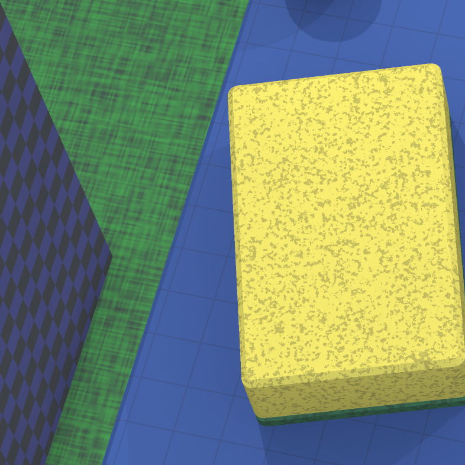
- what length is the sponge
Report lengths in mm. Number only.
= 115
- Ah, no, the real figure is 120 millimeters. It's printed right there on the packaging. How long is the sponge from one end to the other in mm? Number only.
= 120
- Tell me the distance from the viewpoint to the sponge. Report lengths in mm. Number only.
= 1077
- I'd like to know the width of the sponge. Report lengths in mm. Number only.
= 77
